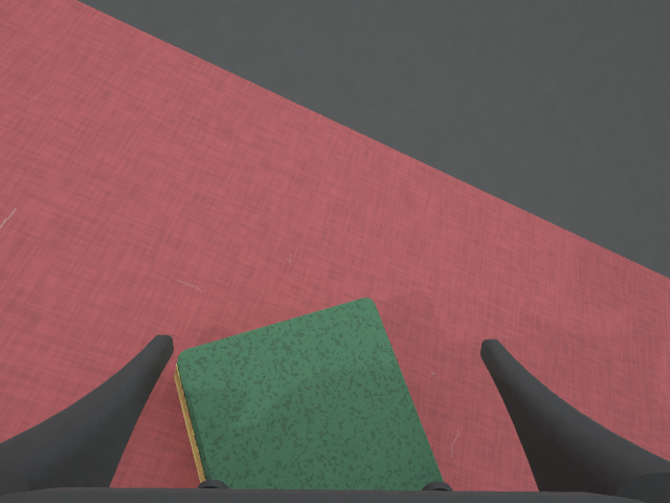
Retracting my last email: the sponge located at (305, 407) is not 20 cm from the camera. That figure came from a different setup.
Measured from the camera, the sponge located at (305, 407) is 12.7 cm away.
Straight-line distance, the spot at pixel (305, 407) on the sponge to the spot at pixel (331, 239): 8 cm.
